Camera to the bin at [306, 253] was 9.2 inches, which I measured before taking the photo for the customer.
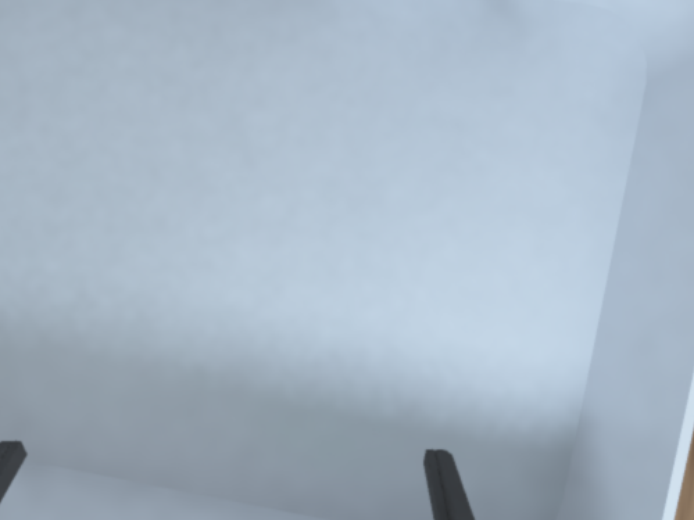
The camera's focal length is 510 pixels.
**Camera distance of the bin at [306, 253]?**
9.2 inches, going by the figure you gave.

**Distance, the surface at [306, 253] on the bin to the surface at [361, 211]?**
I get 1.2 inches.

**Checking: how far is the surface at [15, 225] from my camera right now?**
9.3 inches from the camera.

